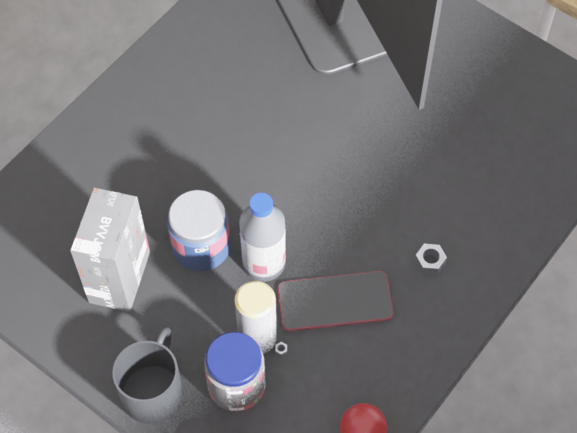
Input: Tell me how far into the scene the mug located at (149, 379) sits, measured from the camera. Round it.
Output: about 1.6 m
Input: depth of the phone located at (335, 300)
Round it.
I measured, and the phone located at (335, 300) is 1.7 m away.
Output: 1.7 m
